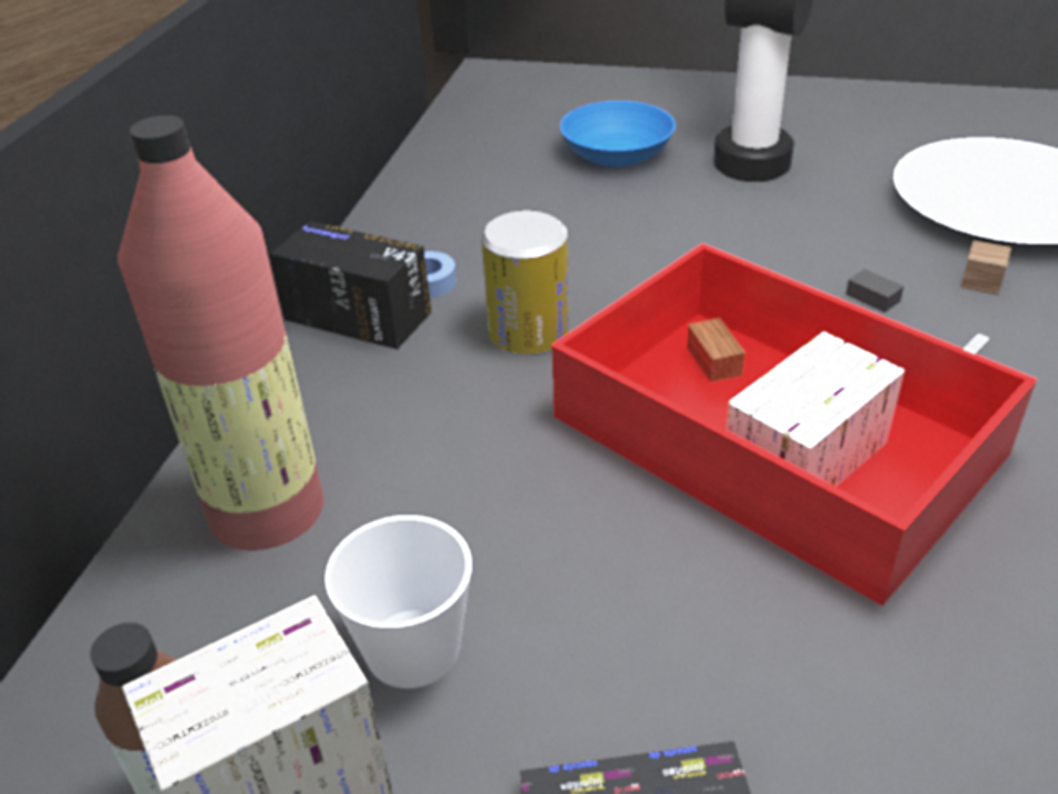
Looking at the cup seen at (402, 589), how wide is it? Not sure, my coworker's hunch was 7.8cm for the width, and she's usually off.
8.3cm
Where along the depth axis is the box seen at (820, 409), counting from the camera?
73.2cm
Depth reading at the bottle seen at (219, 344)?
63.6cm
